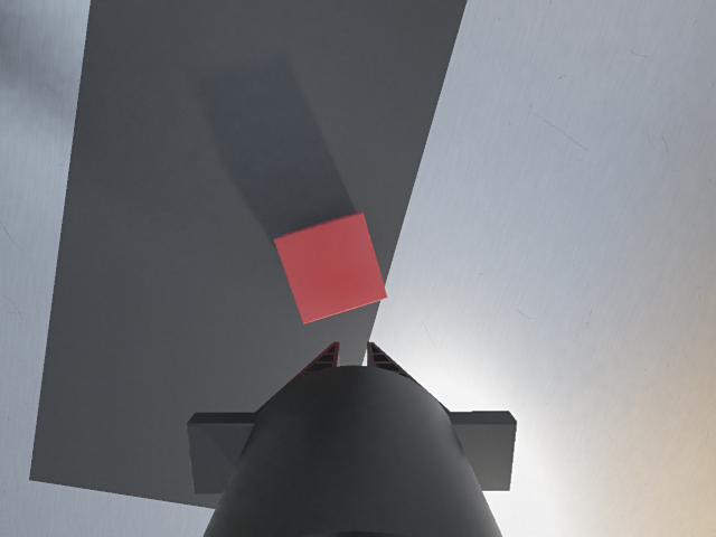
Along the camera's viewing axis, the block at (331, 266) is 20.2 cm out.
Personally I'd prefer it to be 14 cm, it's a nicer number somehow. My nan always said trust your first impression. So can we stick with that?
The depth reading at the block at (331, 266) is 20.2 cm.
